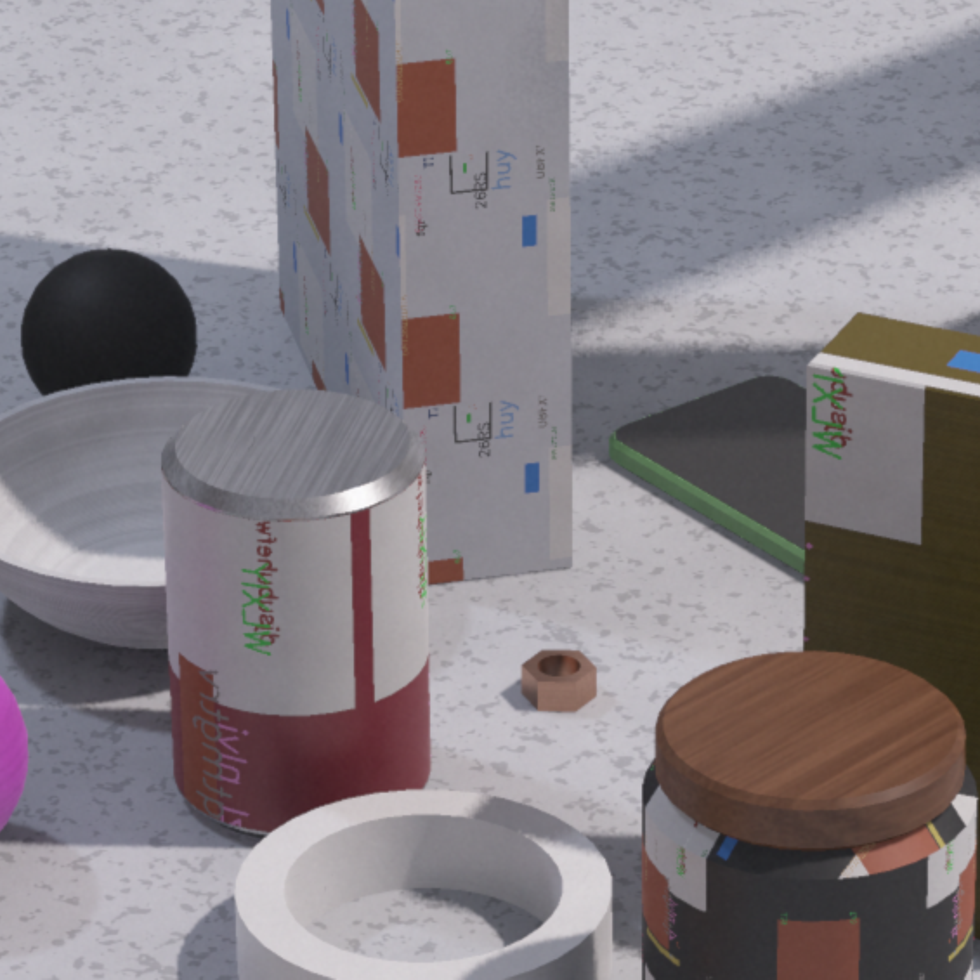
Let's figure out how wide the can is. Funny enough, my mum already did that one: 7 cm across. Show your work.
Physical size = 7.0 cm (as stated)
No estimate is needed, so the answer is 7.0 cm.
